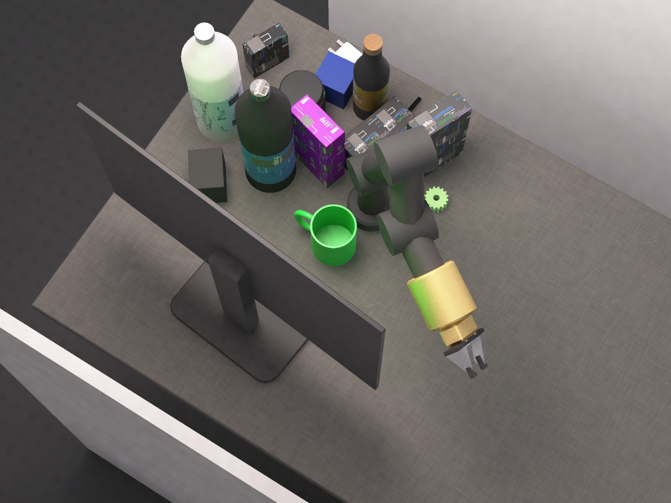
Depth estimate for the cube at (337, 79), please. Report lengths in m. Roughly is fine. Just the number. 2.2
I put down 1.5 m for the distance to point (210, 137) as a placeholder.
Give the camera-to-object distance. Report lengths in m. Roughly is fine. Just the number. 2.2
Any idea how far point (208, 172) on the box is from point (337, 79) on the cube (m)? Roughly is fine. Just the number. 0.3
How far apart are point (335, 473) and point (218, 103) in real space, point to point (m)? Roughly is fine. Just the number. 0.6
